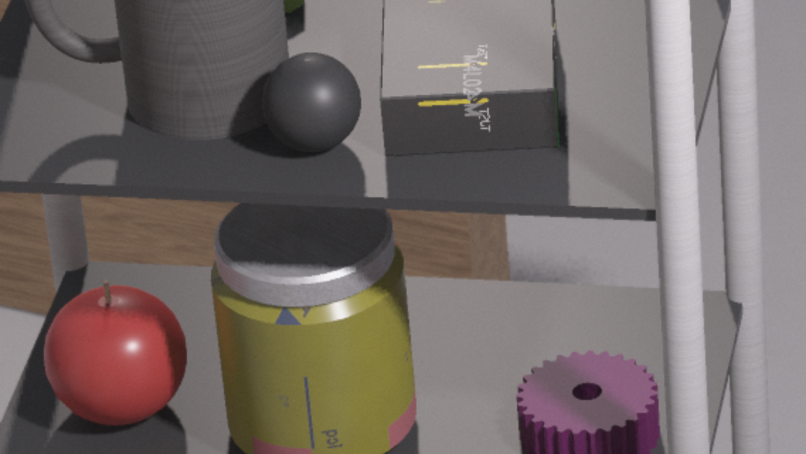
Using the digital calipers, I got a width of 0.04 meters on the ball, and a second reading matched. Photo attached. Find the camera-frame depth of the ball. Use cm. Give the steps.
True size = 4.0 cm (given)
Edges: (262, 102), (360, 102)
Size in pixels = 360 - 262 = 98 px
Focal length ~ 4700 px
Distance from the camera = focal length * true size / size in pixels = 4700 * 4.0 / 98 = 191.8 cm
